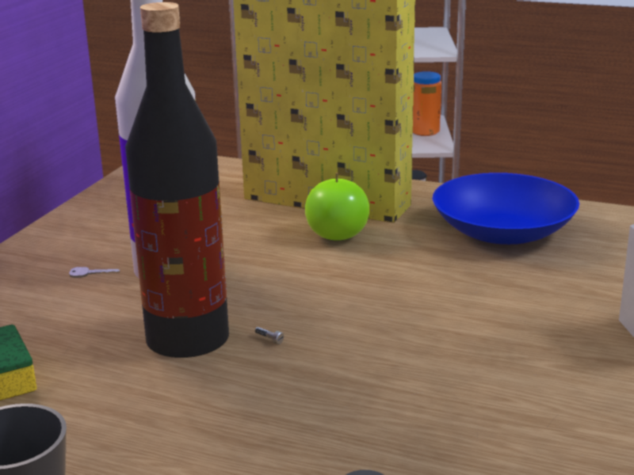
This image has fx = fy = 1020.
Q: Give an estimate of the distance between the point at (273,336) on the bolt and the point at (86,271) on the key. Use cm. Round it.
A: 25
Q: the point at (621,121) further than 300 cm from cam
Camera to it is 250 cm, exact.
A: no
